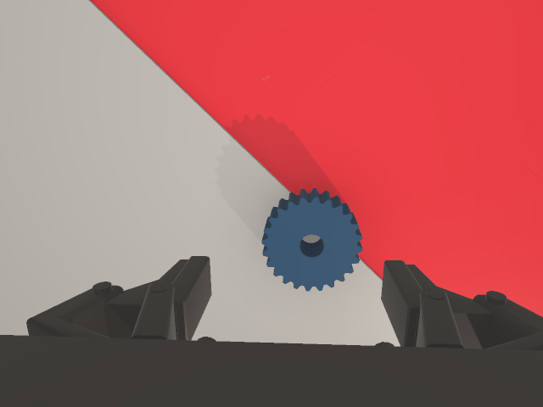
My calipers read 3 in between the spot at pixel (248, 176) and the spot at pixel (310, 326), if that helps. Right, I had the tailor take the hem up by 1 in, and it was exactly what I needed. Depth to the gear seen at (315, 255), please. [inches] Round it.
6
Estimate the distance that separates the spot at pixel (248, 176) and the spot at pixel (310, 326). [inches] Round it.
3
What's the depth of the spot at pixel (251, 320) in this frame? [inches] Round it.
7
